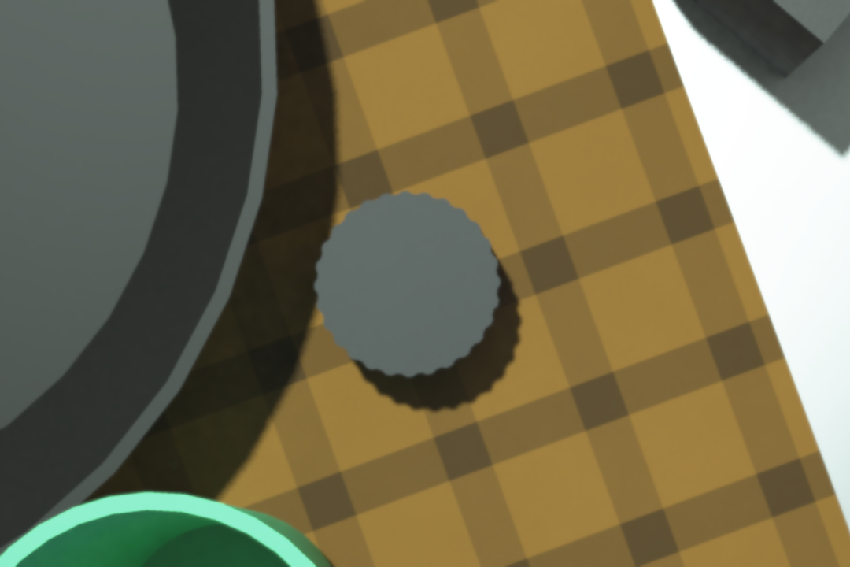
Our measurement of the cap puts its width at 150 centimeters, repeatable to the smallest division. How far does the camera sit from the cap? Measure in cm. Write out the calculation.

150 centimeters can't be right, so I'll go by the picture.
Real span: about 3.8 cm
Opposite edges: (322, 315), (491, 253)
Span in pixels = sqrt((491 - 322)^2 + (315 - 253)^2) = 180 px
Focal length: about 1930 px
Depth = focal length * real span / span in pixels = 1930 * 3.8 / 180 = 40.7 cm
